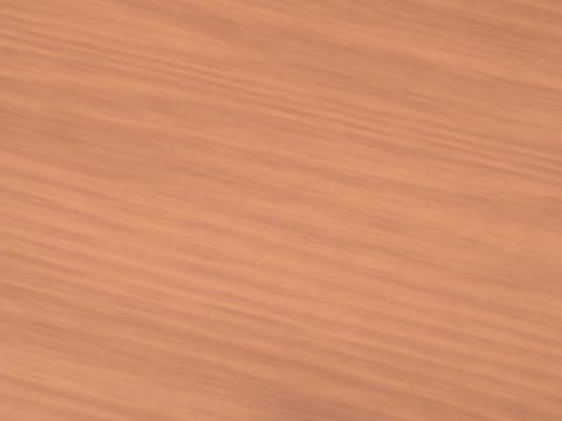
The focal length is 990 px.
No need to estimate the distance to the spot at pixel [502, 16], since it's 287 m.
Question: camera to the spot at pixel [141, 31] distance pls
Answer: about 285 millimetres

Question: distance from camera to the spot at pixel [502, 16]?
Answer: I think there's been a mix-up: it looks like 287 millimetres, not 287 m.

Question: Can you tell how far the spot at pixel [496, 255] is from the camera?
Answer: about 273 millimetres

